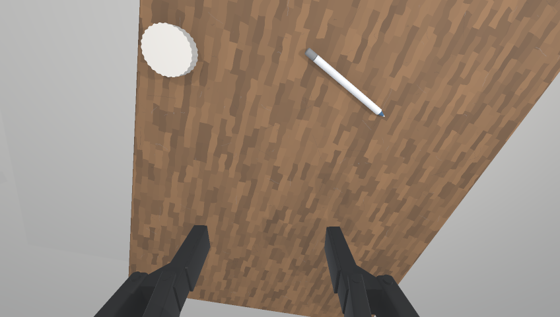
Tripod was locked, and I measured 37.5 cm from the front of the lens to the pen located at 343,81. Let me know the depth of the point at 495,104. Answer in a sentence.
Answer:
It's 41.3 cm away.
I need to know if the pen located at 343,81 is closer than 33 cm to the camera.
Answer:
no
